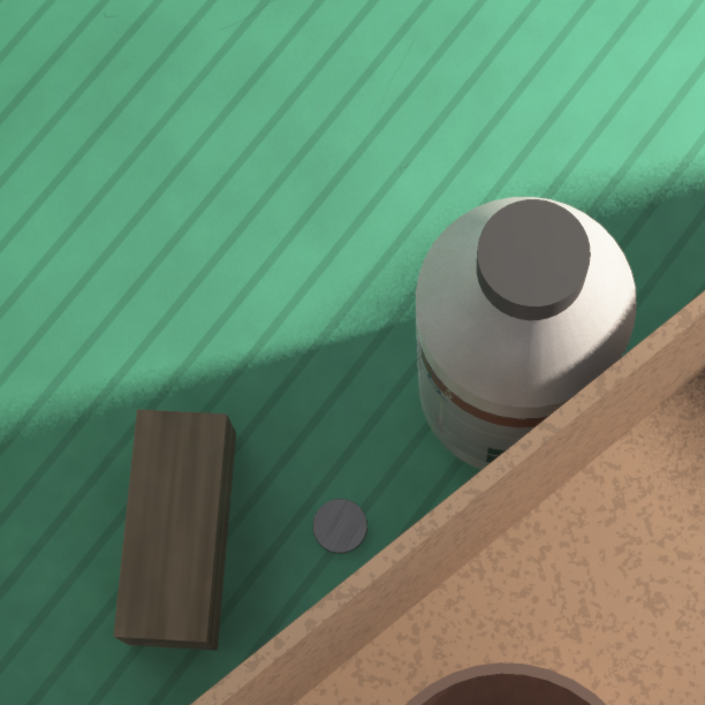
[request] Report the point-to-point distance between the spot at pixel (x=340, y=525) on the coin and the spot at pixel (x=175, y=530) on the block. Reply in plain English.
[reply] The Euclidean distance from the spot at pixel (x=340, y=525) on the coin to the spot at pixel (x=175, y=530) on the block measures 0.058 m.
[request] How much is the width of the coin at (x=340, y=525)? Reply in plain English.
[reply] The width of the coin at (x=340, y=525) is 0.018 m.
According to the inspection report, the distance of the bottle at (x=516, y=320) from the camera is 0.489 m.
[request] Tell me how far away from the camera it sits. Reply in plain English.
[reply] The bottle at (x=516, y=320) sits 0.489 m from the camera.
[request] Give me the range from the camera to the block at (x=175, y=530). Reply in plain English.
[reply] Seen from the camera, the block at (x=175, y=530) lies at a depth of 0.577 m.
